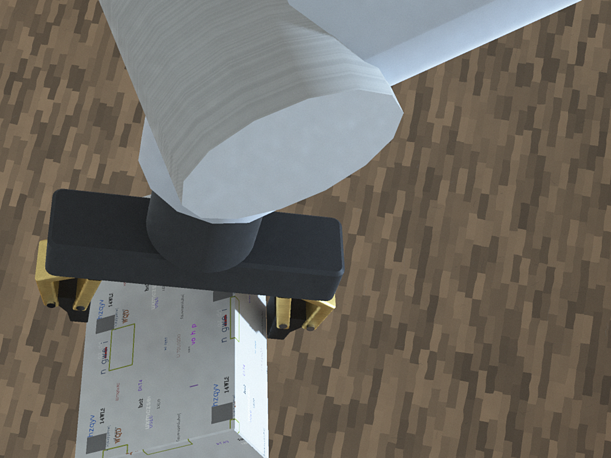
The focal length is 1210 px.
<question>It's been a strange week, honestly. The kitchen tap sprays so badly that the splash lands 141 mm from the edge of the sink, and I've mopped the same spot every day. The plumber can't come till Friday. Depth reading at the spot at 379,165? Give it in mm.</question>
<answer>2061 mm</answer>
